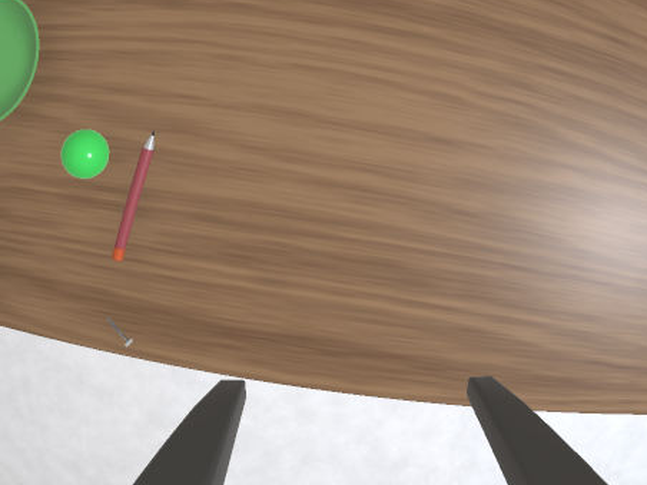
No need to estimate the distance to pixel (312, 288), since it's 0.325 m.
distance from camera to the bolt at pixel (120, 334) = 0.324 m.
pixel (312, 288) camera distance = 0.325 m.
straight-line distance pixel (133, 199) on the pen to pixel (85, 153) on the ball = 0.045 m.
